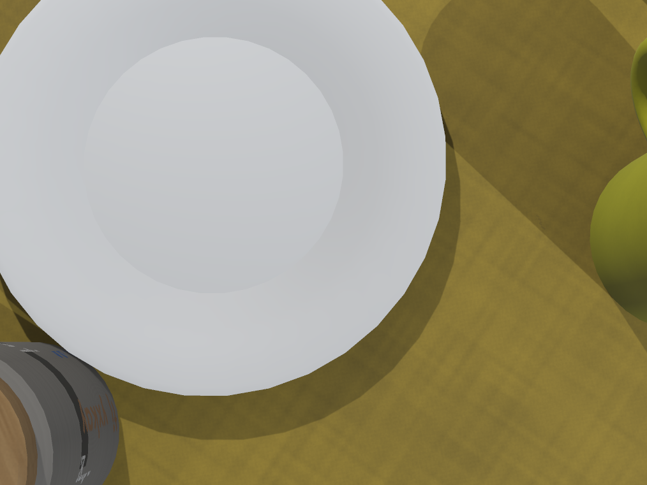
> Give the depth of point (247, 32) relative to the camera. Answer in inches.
18 inches
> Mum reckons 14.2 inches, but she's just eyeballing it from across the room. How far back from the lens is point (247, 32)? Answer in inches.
18 inches
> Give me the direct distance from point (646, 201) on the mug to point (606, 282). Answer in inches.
3.1 inches
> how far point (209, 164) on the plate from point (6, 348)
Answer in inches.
4.8 inches
